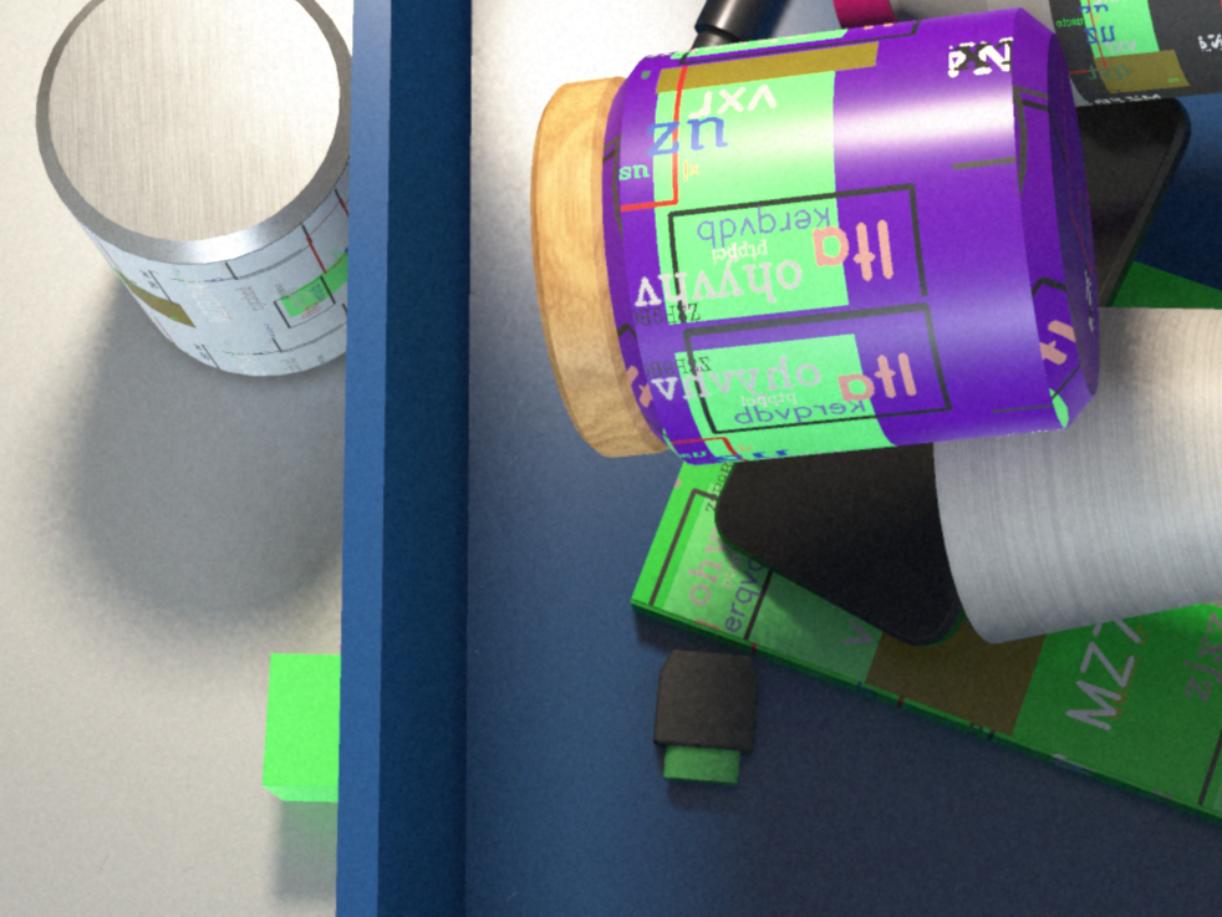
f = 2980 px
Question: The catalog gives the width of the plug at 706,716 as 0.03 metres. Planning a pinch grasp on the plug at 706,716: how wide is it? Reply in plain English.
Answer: No need to estimate: it's 0.03 metres.

